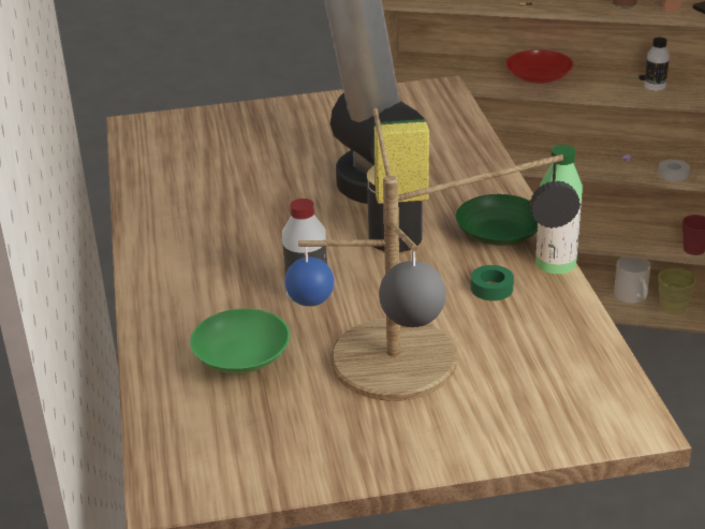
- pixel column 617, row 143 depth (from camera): 3023 mm
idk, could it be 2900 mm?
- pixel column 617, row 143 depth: 3023 mm
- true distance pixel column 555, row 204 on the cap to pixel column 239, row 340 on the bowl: 427 mm
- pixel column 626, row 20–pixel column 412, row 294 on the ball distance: 1643 mm
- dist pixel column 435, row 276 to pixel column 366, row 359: 289 mm
